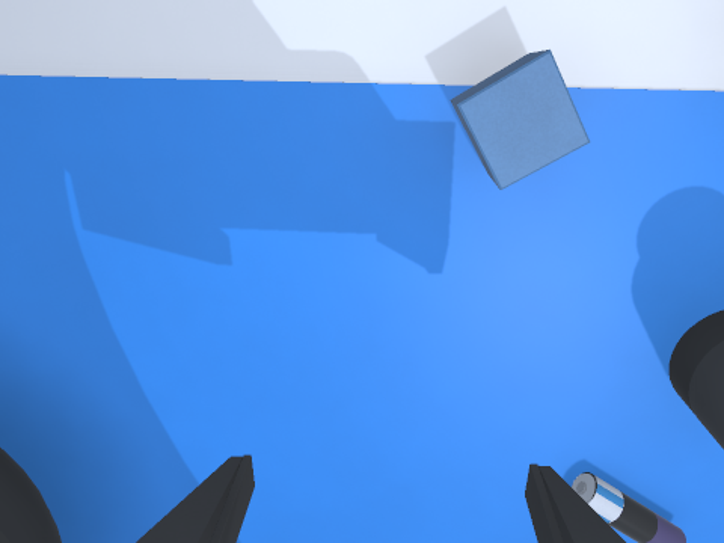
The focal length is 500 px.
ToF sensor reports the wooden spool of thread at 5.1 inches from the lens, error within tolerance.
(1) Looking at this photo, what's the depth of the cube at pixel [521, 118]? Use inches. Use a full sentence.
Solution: The camera sees the cube at pixel [521, 118] at a depth of 5.2 inches.
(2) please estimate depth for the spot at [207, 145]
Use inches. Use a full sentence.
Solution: The camera sees the spot at [207, 145] at a depth of 6.7 inches.
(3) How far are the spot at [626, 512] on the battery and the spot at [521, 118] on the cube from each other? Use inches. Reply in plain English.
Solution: Straight-line distance, the spot at [626, 512] on the battery to the spot at [521, 118] on the cube: 6.5 inches.
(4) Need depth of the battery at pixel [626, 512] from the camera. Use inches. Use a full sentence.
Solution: The depth of the battery at pixel [626, 512] is 7.7 inches.
